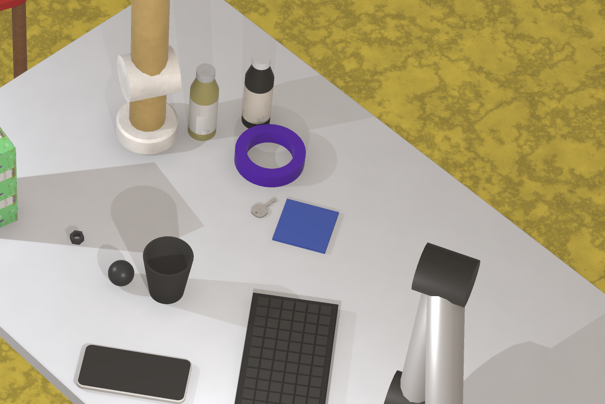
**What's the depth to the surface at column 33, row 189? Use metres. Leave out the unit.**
3.46

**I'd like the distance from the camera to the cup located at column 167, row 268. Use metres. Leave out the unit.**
3.36

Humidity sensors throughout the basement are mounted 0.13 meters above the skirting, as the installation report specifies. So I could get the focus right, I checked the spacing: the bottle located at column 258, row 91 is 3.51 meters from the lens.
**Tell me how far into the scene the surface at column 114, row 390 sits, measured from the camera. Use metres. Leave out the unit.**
3.22

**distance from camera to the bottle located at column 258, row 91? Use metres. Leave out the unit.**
3.51

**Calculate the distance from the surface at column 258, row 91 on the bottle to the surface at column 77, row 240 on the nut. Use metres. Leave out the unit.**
0.38

